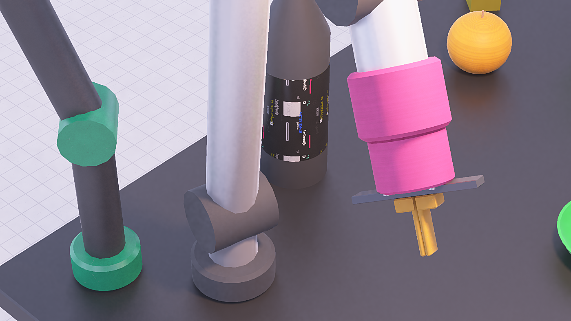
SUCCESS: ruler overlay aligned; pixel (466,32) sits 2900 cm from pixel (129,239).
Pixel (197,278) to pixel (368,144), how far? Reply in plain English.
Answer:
Roughly 40.5 cm in a straight line.
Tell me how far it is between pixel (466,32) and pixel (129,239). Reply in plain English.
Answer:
That 2900 cm doesn't fit this picture. I'd estimate 51.3 cm.
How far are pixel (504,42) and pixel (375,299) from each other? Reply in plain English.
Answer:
I'd say 42.7 cm.
